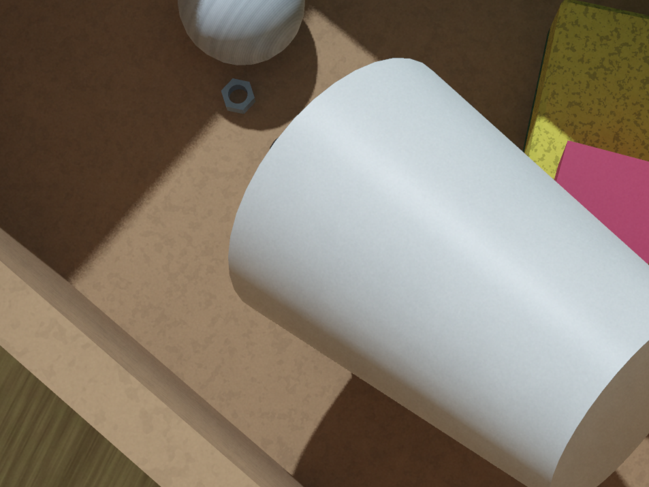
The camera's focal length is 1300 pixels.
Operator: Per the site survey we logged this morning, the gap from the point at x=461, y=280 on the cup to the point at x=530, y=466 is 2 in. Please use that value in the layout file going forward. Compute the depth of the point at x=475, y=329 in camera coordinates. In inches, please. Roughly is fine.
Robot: ~13 in
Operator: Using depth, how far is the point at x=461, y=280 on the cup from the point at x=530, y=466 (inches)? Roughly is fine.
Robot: 2 in
